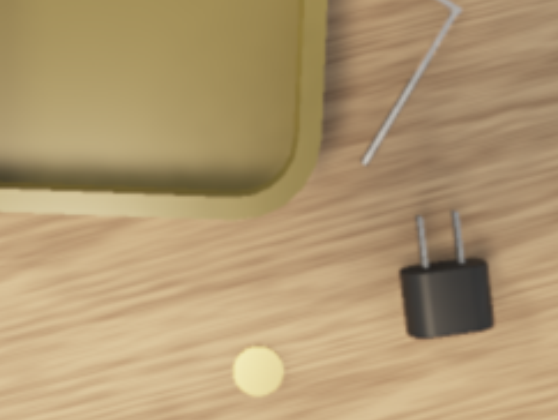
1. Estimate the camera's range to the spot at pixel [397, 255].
14.4 inches
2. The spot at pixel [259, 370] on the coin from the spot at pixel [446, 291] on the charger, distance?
2.9 inches
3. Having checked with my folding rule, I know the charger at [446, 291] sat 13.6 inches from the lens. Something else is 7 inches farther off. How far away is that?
20.6 inches
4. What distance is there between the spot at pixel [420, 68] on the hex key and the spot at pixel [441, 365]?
4.2 inches
